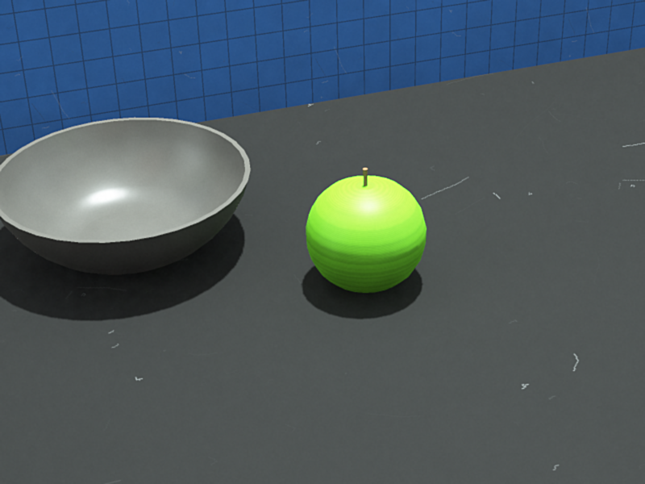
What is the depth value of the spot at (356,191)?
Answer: The camera is 67.8 centimetres from the spot at (356,191).
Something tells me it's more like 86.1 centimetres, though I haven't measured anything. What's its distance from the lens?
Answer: I'd estimate 67.8 centimetres.
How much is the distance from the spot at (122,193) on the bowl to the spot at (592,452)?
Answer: roughly 34.9 centimetres
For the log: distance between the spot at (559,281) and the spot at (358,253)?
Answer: Close to 12.3 centimetres.
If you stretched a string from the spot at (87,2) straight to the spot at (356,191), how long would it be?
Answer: I'd say 45.3 centimetres.
